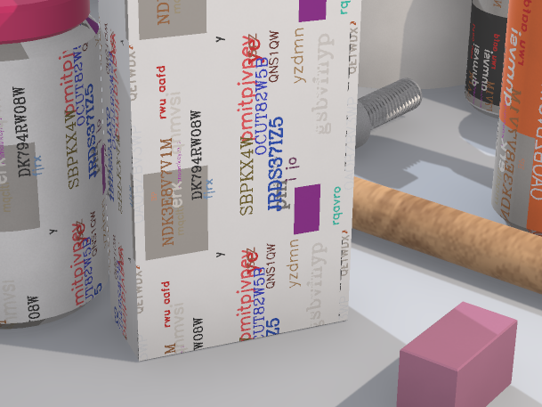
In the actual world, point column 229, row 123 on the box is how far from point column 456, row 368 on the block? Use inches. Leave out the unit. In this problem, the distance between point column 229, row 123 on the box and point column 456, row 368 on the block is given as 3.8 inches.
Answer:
3.8
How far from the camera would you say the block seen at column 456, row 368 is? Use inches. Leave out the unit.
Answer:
14.4
